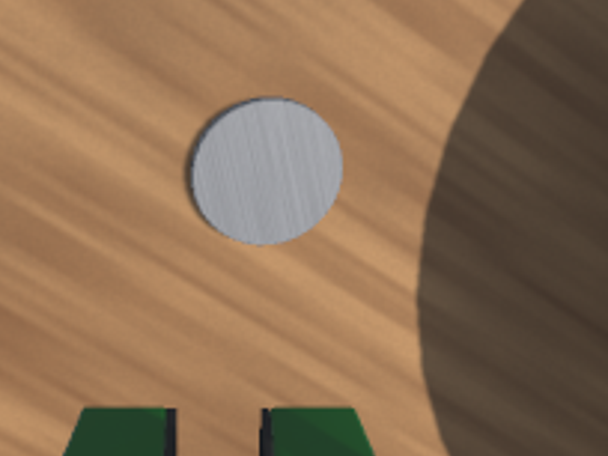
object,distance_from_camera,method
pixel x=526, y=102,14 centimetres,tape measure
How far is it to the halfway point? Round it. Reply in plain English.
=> That comes to 7 centimetres.
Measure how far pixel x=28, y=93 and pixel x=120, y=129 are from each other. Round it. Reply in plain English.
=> It comes to 1 centimetre.
